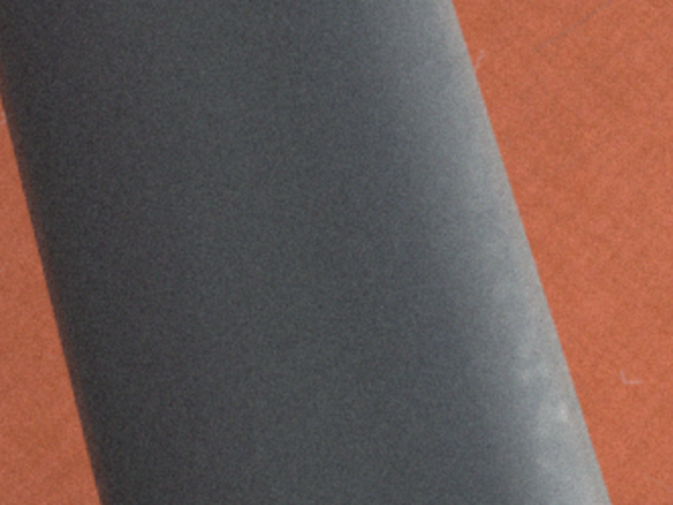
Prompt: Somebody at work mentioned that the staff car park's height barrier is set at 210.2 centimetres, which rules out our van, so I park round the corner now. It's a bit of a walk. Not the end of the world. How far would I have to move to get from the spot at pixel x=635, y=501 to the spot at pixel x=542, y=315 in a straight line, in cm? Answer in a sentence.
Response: The spot at pixel x=635, y=501 and the spot at pixel x=542, y=315 are 76.2 cm apart.

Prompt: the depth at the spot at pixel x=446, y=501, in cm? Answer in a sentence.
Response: The distance from the camera to the spot at pixel x=446, y=501 is 56.3 cm.

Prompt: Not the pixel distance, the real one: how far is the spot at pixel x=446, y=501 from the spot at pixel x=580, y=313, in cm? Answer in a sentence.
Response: A straight line from the spot at pixel x=446, y=501 to the spot at pixel x=580, y=313 would be 80.8 cm long.

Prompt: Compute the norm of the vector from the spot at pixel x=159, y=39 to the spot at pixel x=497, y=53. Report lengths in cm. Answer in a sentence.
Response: The straight-line distance between the spot at pixel x=159, y=39 and the spot at pixel x=497, y=53 is 78.1 cm.

